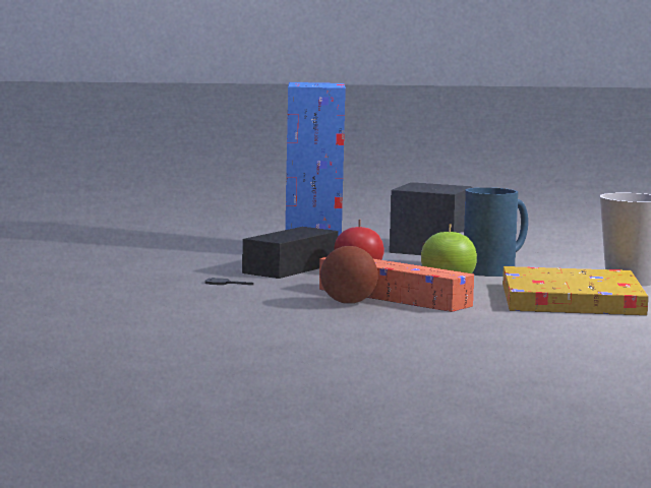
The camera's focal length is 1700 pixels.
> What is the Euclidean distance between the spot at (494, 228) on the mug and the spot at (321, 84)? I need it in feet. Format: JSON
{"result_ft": 1}
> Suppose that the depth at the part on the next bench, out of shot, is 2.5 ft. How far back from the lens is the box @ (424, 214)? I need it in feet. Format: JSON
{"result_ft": 8}
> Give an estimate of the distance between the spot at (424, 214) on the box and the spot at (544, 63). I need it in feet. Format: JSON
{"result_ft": 11}
